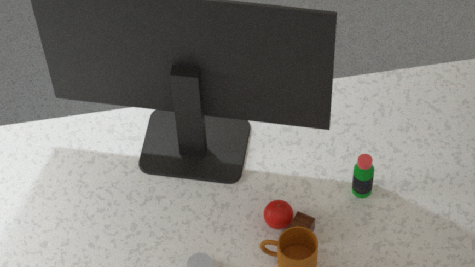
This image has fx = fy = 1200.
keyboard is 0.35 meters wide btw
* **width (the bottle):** 0.04 meters
